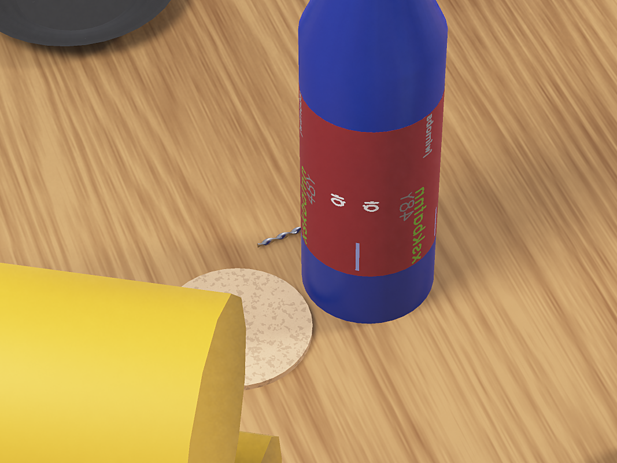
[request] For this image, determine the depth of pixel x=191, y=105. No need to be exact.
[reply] Its depth is about 126cm.
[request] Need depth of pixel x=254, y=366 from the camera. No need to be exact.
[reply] It's about 111cm away.
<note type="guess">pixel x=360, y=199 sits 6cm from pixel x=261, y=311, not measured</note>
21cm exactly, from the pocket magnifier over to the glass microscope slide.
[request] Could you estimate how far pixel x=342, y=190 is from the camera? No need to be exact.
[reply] Depth: 107cm.
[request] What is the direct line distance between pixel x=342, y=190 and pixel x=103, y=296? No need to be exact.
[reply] 37cm
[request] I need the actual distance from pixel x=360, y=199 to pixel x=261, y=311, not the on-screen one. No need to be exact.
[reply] ~11cm
